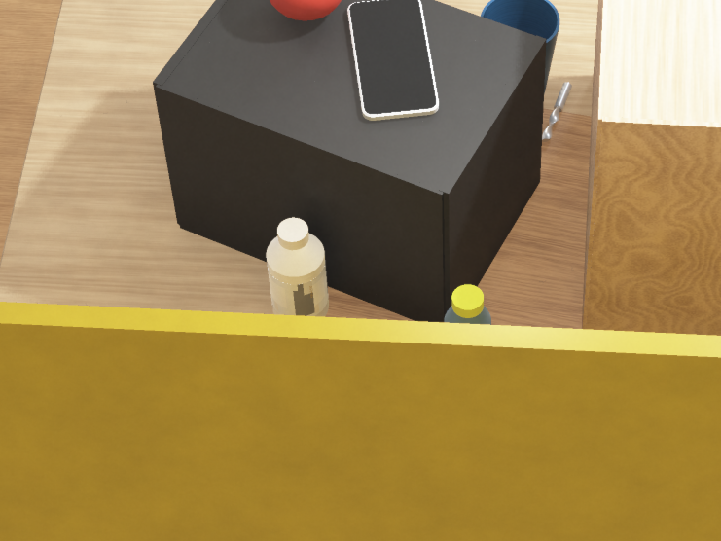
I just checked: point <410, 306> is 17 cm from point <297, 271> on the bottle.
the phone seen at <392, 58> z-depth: 274 cm
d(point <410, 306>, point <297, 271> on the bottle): 17 cm
